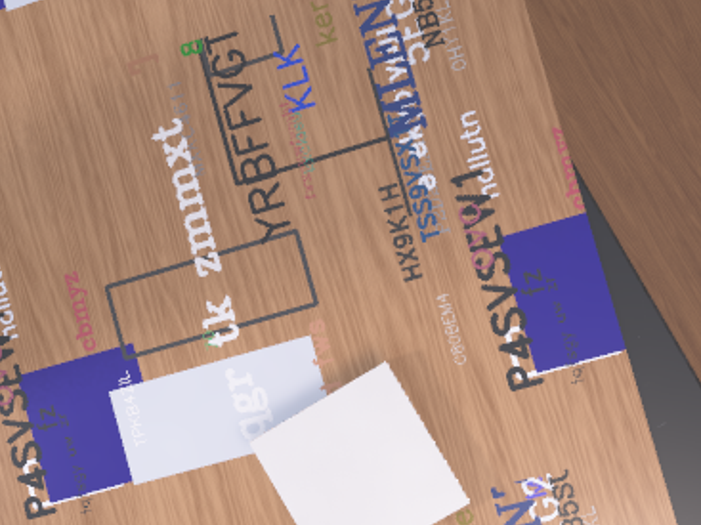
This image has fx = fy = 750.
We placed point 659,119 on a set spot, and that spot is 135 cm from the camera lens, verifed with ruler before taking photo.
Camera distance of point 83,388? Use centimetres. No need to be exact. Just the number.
42
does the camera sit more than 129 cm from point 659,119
yes
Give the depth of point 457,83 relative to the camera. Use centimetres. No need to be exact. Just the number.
41
